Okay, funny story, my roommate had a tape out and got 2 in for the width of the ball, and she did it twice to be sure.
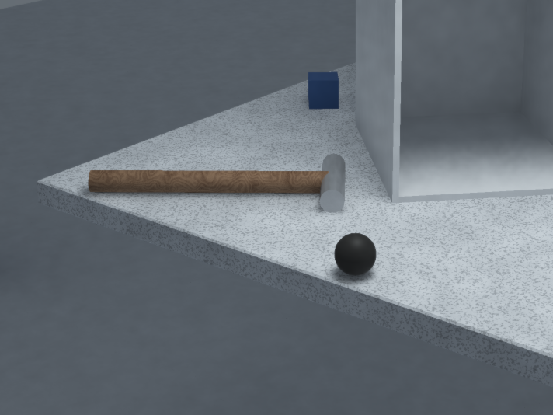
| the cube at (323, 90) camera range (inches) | 76.9 |
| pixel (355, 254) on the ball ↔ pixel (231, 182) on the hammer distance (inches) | 12.7 |
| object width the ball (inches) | 2 |
